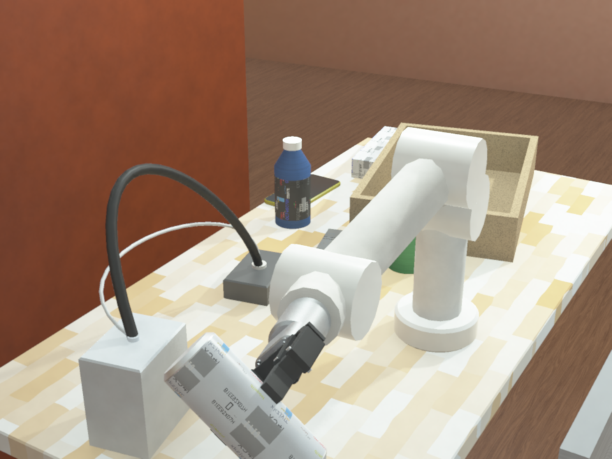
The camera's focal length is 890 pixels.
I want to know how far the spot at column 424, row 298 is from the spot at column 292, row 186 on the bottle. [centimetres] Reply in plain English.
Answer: Around 38.1 cm, point to point.
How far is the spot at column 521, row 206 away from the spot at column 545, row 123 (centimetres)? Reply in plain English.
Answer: It's about 316.5 cm.
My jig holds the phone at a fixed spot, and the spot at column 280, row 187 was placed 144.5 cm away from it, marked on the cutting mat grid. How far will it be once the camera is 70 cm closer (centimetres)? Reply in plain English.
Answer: It works out to 74.5 cm.
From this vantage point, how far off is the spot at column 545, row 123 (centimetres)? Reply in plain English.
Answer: Depth: 440.4 cm.
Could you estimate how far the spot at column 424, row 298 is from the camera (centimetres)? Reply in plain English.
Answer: It's 113.6 cm away.
